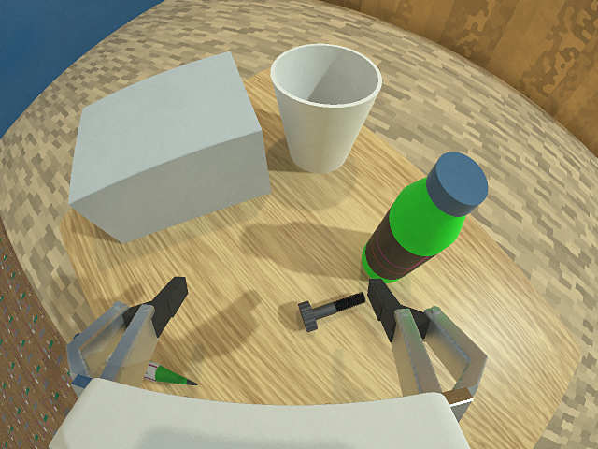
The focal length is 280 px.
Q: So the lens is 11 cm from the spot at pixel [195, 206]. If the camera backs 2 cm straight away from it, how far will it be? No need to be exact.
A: 13 cm
